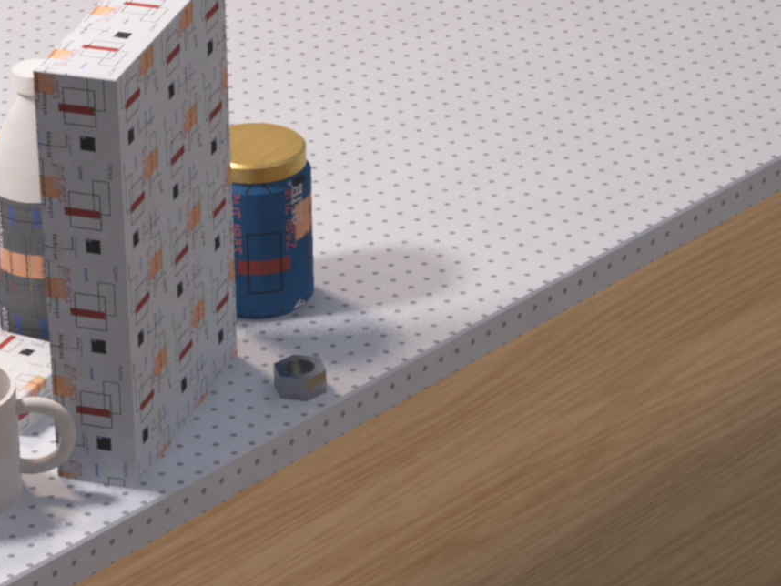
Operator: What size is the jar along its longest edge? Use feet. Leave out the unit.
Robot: 0.4
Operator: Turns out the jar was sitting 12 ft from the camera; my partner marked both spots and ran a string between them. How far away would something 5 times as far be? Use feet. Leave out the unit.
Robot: 60
